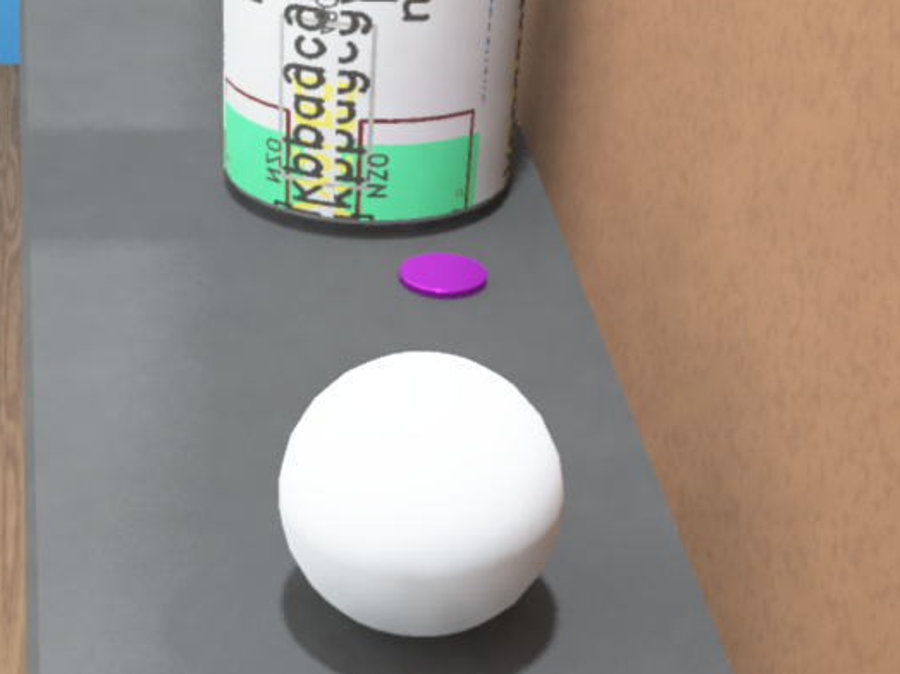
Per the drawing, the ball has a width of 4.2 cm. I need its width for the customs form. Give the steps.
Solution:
Physical size = 4.2 cm (from the question)
No estimate is needed, so the answer is 4.2 cm.
